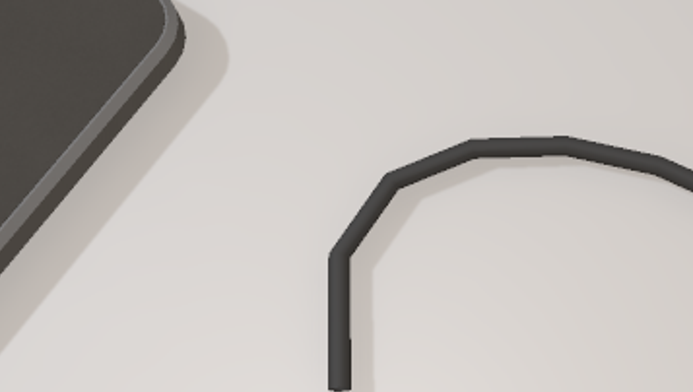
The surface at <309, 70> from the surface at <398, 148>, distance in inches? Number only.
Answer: 1
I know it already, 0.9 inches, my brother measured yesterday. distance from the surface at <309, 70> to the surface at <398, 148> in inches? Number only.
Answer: 0.9
